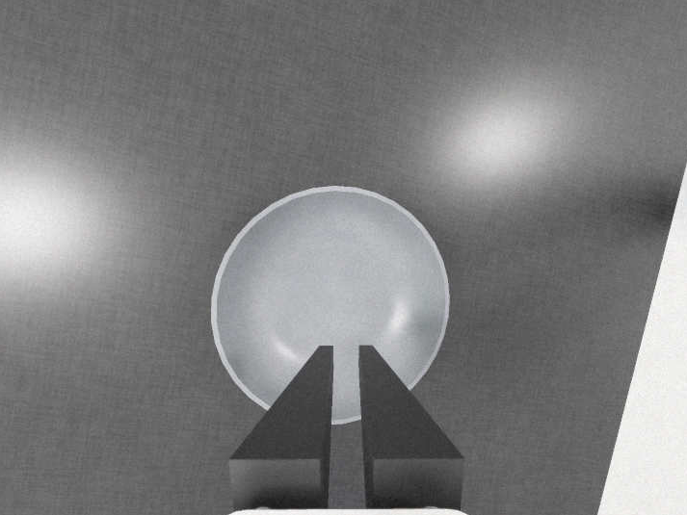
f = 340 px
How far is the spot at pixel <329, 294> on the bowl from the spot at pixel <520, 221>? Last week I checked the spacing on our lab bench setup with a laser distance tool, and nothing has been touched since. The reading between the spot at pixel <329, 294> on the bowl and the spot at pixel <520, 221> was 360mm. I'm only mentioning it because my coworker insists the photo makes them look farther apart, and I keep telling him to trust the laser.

360mm

